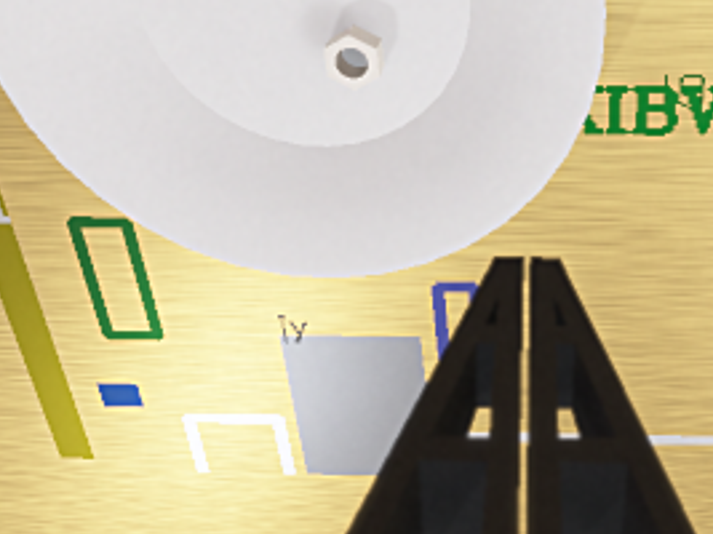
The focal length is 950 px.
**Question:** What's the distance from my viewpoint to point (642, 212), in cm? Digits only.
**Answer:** 25.2

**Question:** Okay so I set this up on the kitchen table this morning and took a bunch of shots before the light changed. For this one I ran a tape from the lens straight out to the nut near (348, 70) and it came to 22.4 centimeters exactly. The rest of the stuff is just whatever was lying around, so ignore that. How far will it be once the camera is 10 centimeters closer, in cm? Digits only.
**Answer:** 12.4

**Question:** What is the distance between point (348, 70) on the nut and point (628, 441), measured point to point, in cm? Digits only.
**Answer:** 15.8

